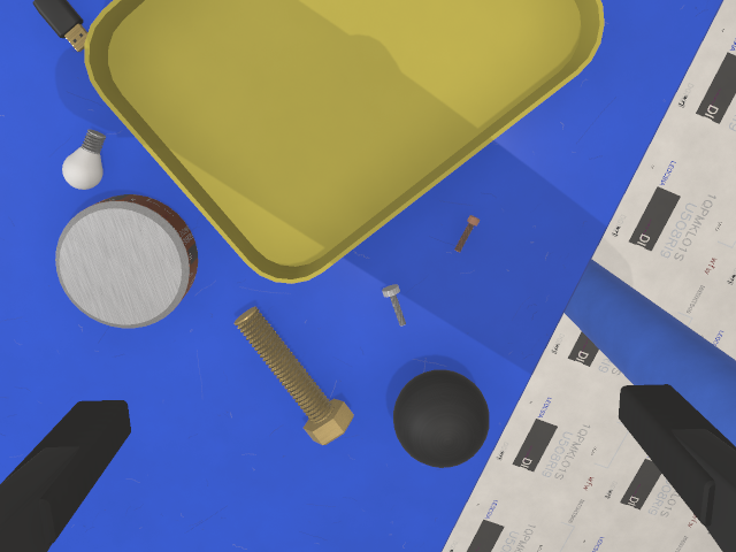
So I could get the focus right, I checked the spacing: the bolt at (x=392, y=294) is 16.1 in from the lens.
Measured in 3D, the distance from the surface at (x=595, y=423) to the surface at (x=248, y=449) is 34.7 in.
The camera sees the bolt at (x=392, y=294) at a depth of 16.1 in.
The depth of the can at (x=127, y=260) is 14.8 in.
